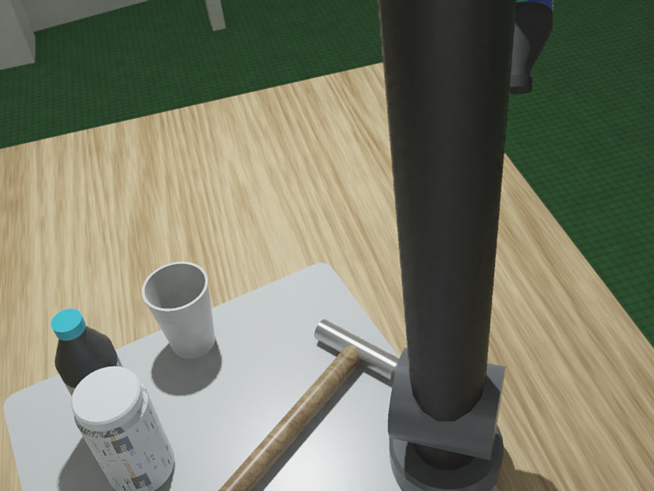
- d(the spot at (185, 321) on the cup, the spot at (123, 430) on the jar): 17.3 centimeters
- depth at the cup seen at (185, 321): 84.8 centimeters
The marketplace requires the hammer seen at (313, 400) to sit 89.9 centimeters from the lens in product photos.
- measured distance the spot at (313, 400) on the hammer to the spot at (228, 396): 10.8 centimeters
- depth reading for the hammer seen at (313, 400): 82.2 centimeters
